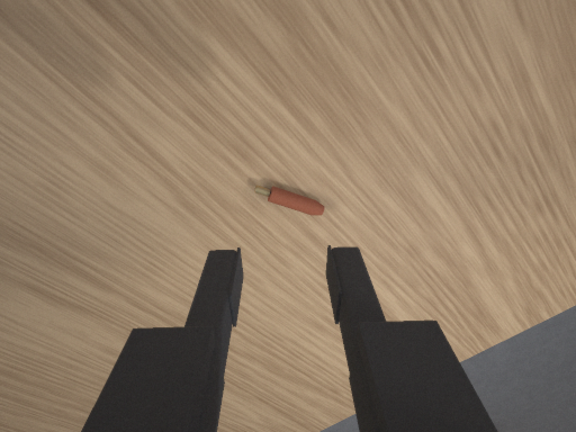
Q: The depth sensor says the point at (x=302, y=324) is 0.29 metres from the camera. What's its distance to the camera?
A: 0.29 metres
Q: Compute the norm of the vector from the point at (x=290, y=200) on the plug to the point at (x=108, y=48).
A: 0.138 metres
